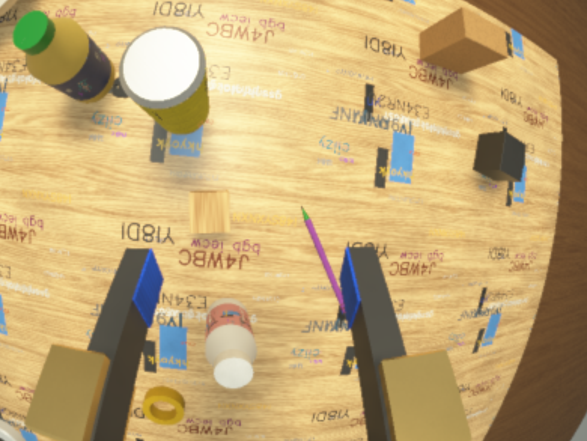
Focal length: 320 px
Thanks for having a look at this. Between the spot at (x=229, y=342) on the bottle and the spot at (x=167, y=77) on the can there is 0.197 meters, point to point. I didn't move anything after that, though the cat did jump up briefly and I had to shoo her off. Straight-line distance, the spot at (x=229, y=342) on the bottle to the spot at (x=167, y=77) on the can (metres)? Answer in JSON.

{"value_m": 0.197}

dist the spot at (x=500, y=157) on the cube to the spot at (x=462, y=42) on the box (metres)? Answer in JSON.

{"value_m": 0.144}

